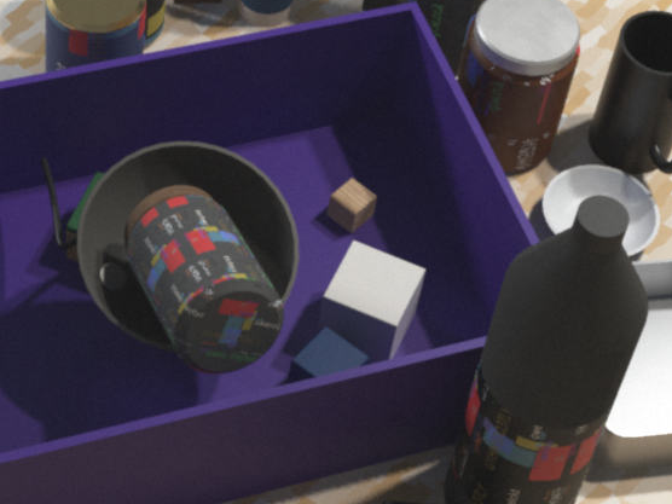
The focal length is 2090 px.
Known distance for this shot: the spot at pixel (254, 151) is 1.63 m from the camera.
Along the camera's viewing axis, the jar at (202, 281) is 1.34 m out.
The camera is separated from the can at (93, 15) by 1.55 m.
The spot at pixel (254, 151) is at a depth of 1.63 m.
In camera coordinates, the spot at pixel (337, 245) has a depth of 1.58 m.
